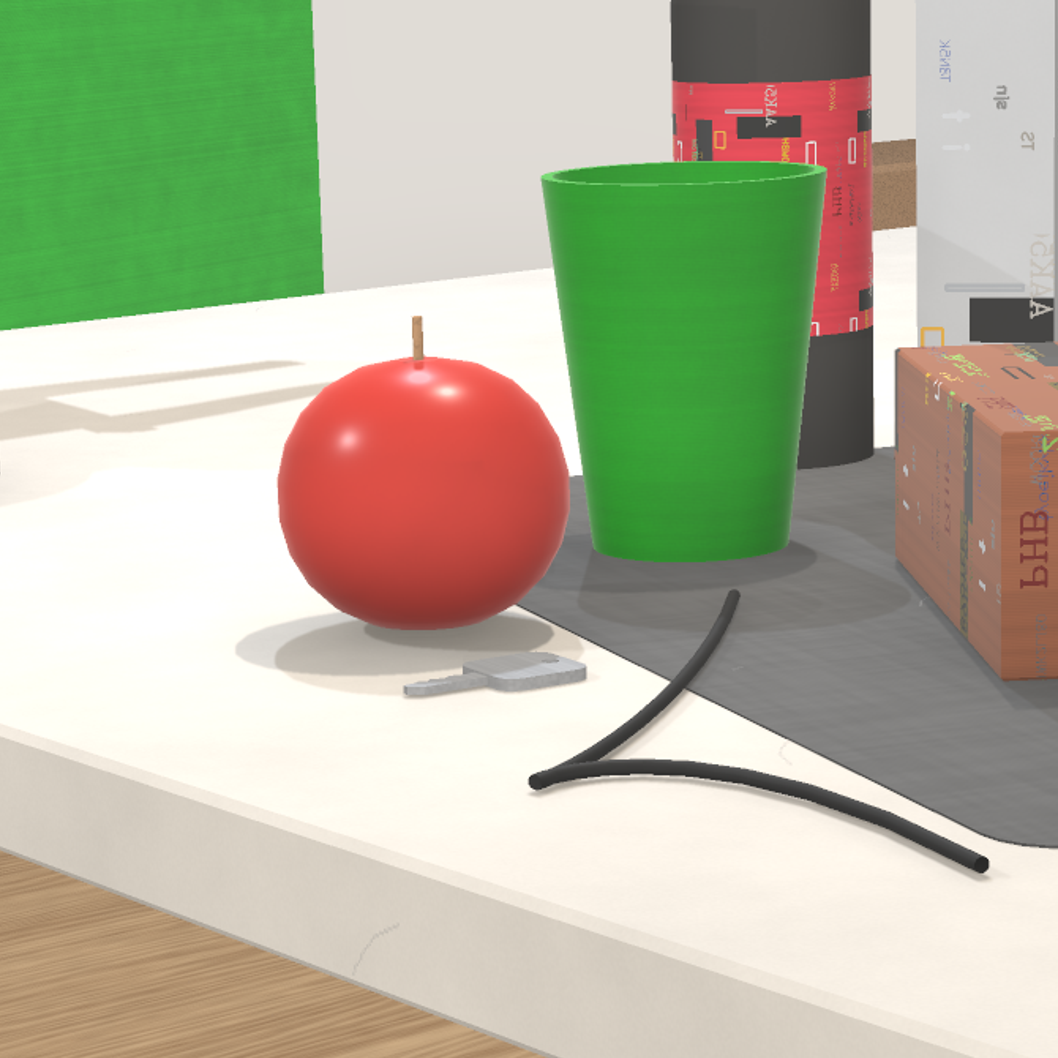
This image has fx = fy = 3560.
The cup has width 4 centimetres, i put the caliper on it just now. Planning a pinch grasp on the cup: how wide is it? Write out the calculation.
True size: about 4.0 cm, as given
There's nothing to calculate: the width is 4.0 cm.
